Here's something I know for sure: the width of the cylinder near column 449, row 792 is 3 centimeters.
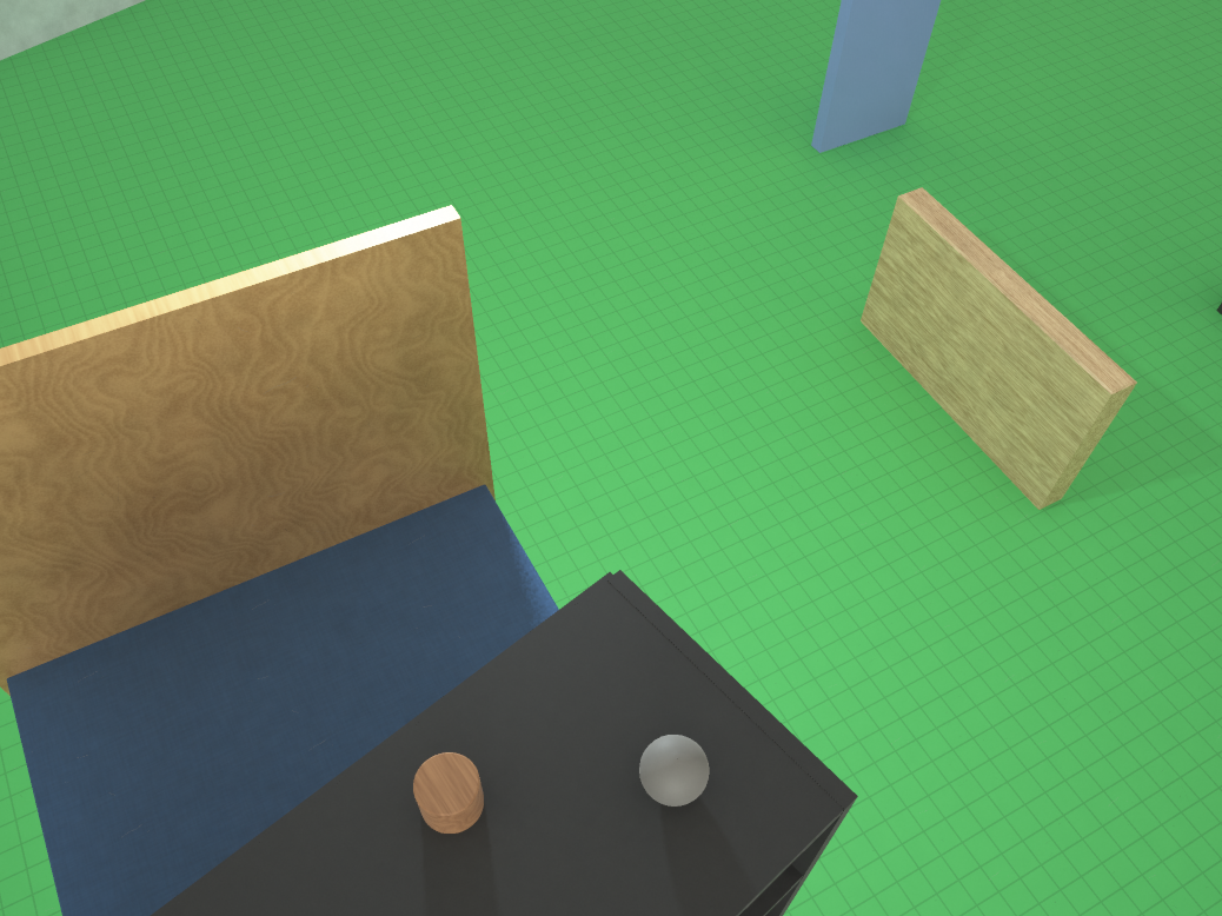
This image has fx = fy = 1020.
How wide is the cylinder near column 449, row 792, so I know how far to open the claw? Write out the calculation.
Real size = 3.0 cm (from the question)
So the width is 3.0 cm.
